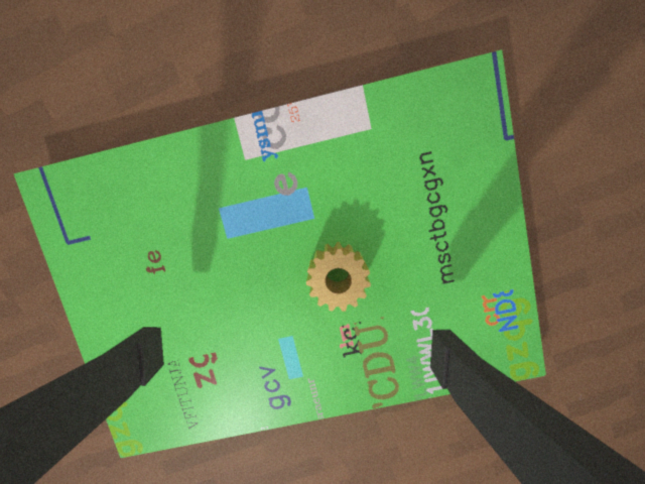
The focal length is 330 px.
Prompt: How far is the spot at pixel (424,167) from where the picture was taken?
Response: 5.5 in

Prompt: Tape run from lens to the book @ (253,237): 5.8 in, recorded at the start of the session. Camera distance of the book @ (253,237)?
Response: 5.8 in

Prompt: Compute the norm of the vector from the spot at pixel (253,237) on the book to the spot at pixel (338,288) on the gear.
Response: 1.8 in

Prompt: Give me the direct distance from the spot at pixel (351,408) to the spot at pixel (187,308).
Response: 3.7 in

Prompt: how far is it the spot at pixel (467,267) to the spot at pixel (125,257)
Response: 6.1 in

